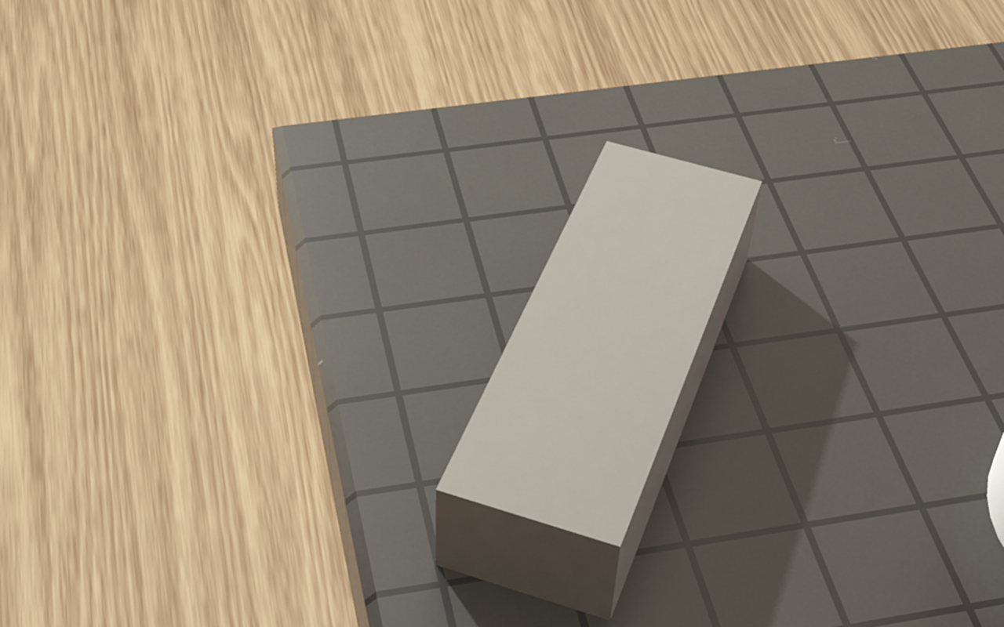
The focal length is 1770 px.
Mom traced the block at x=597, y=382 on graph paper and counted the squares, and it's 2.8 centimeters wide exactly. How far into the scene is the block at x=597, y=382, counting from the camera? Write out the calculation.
True size = 2.8 cm, as given
Opposite edges: (509, 339), (691, 408)
Size in the image = √((691 − 509)² + (408 − 339)²) = 195 px
Distance = focal length × true size ÷ size in the image = 1770 × 2.8 ÷ 195 = 25.4 cm
